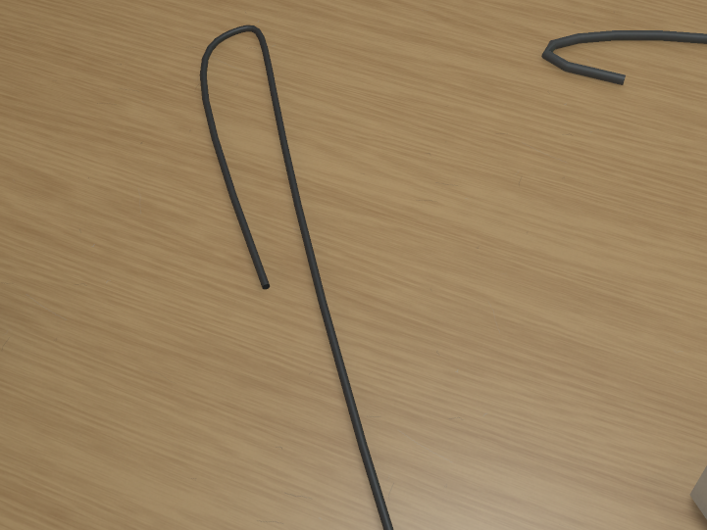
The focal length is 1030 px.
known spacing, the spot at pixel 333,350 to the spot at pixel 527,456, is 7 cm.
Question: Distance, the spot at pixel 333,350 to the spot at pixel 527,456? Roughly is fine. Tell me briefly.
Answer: I'll go with the given 7 cm.

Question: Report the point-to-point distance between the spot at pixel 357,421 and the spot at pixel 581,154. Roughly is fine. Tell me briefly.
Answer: I get 15 cm.

